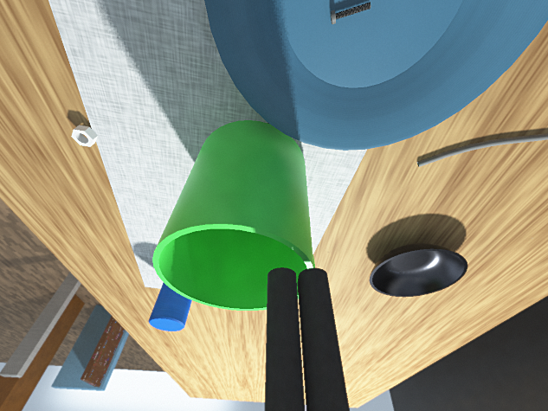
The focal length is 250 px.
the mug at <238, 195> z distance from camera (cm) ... 12.1
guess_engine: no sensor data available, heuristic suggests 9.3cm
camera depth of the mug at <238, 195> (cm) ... 12.1
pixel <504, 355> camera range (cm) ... 53.5
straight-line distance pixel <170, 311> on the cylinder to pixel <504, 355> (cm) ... 67.9
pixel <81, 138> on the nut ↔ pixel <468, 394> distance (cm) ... 90.7
